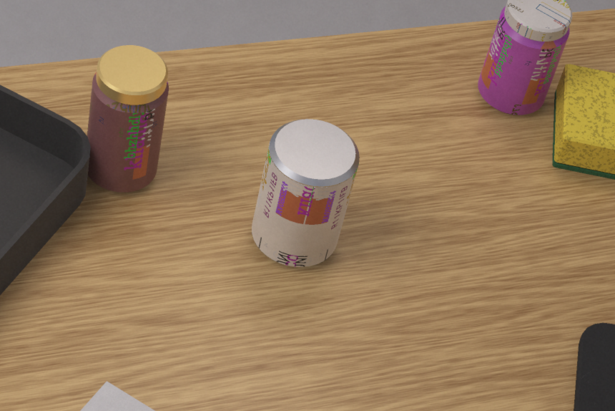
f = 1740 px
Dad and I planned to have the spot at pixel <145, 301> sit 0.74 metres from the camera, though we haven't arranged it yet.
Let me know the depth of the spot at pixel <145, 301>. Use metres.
1.41 metres
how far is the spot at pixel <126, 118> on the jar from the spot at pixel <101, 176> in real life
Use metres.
0.08 metres
